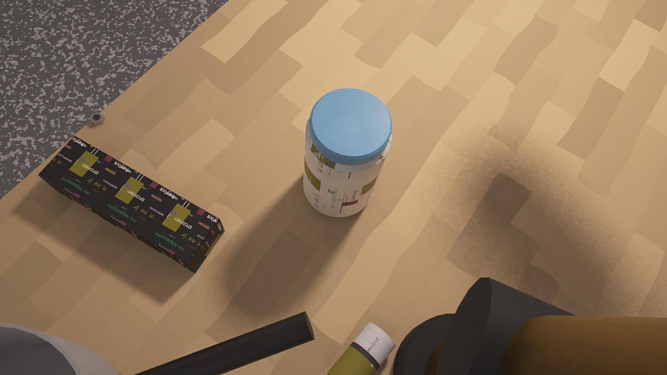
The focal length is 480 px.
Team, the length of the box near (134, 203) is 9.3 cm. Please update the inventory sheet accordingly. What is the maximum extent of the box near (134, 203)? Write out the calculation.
Real size = 9.3 cm (from the question)
So the length is 9.3 cm.
